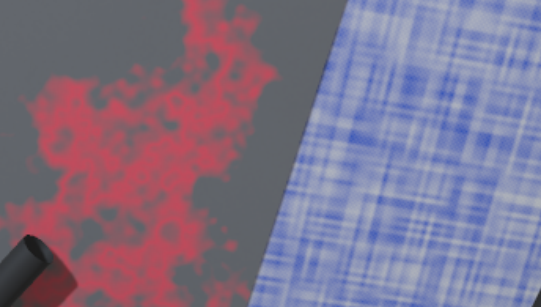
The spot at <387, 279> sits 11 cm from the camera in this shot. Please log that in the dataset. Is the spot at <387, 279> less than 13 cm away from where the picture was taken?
yes
